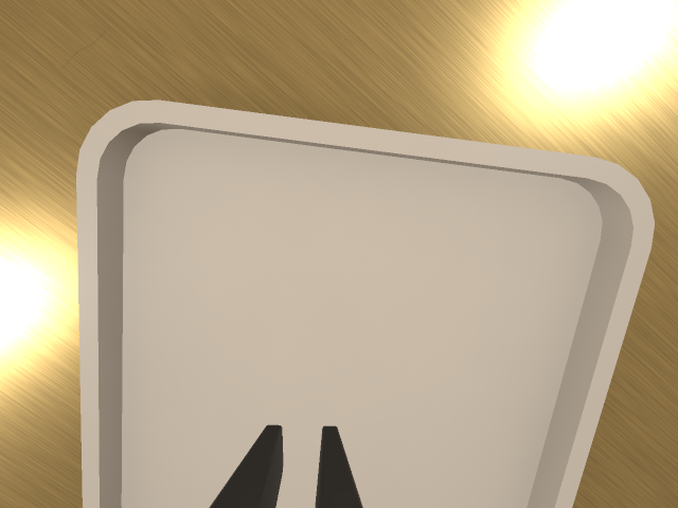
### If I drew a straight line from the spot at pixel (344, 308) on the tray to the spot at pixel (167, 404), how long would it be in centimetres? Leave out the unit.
8.5

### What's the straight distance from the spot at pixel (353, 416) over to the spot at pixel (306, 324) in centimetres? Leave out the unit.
4.5

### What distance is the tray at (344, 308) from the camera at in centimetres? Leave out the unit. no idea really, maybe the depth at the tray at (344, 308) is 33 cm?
14.4

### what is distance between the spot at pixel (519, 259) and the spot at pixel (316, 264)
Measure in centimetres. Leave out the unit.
7.7

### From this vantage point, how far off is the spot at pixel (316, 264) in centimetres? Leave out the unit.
14

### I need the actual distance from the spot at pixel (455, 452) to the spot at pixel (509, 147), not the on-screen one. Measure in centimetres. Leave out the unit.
12.4

